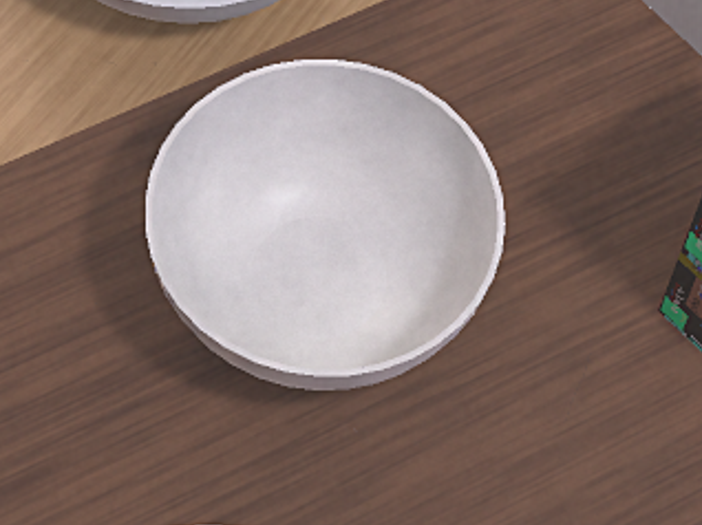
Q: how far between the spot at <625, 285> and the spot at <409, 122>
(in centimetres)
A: approx. 13 cm
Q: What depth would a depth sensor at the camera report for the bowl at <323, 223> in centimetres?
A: approx. 120 cm
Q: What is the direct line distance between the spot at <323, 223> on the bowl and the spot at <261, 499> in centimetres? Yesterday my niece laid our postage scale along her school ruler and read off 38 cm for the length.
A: approx. 14 cm
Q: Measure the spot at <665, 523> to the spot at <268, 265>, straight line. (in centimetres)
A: approx. 22 cm
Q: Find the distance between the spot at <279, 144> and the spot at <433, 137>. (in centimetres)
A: approx. 7 cm
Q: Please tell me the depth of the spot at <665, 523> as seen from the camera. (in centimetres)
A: approx. 115 cm
